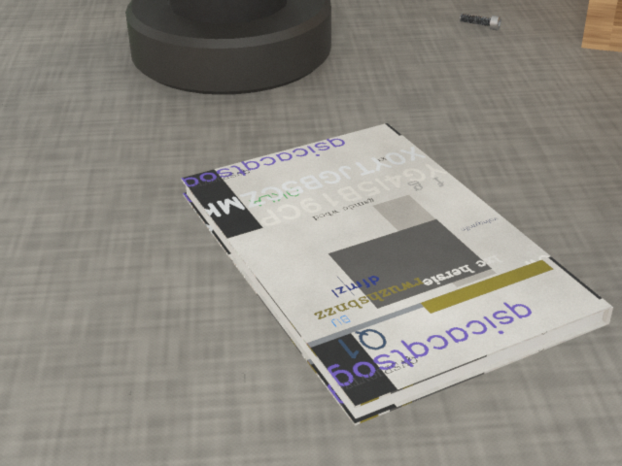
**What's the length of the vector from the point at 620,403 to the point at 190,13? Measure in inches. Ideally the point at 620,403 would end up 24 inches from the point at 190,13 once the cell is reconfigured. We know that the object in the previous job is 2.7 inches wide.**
13.2

